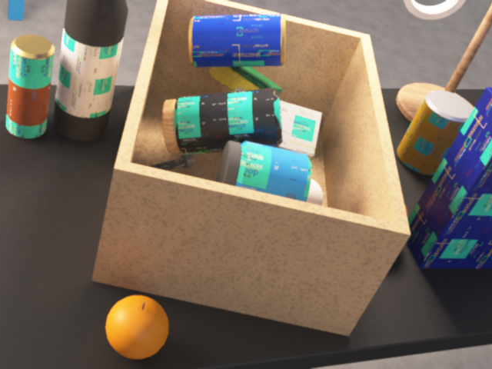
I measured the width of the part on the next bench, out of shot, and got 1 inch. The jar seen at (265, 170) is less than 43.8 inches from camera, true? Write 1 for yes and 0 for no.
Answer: 1
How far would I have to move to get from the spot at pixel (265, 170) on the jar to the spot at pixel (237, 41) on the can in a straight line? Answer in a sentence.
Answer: The direct distance between the spot at pixel (265, 170) on the jar and the spot at pixel (237, 41) on the can works out to 7.9 inches.
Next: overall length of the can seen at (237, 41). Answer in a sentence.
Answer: The longest visible dimension of the can seen at (237, 41) is 4.8 inches.
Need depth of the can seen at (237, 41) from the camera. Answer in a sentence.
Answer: Seen from the camera, the can seen at (237, 41) lies at a depth of 35.9 inches.
